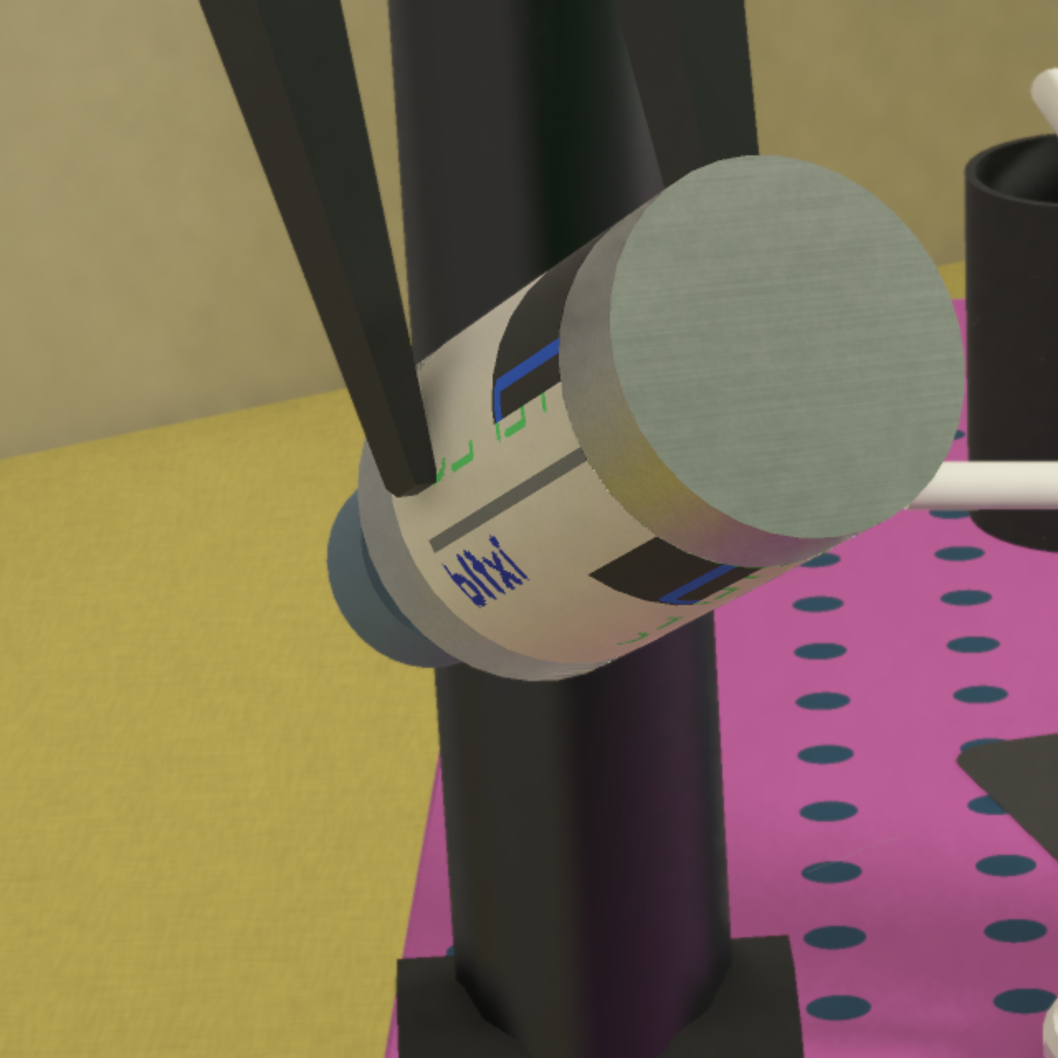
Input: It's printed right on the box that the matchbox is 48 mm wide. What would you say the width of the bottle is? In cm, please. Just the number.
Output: 4.9
